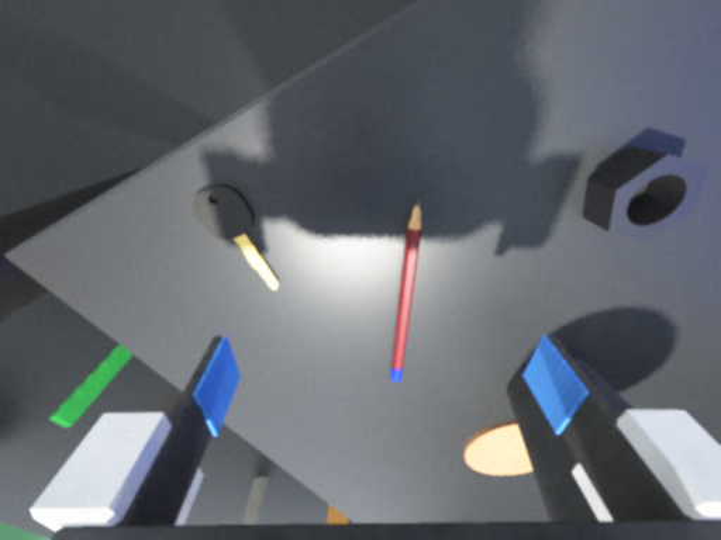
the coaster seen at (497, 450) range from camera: 24.3 centimetres
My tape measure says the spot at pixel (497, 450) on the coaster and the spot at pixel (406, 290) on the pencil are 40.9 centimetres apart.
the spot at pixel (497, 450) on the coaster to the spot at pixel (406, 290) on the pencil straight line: 40.9 centimetres
